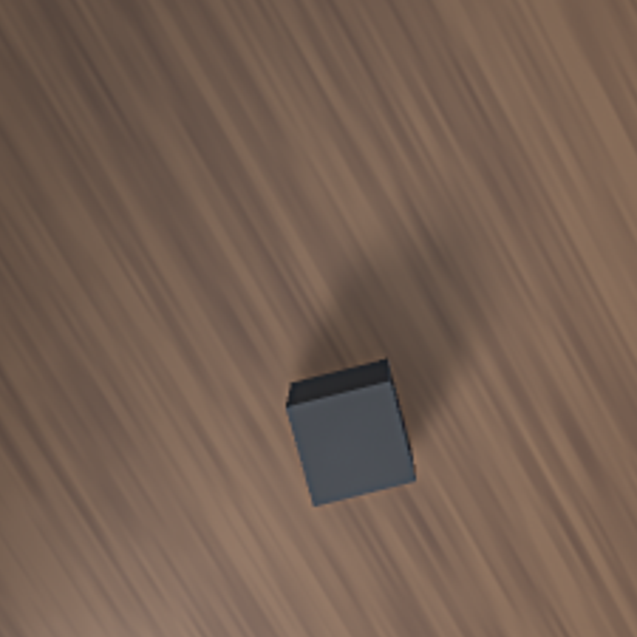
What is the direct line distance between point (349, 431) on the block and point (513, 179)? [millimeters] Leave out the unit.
71

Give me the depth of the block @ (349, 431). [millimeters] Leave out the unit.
310

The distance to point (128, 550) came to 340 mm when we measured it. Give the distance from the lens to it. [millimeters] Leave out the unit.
340

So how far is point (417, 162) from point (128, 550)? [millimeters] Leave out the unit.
119

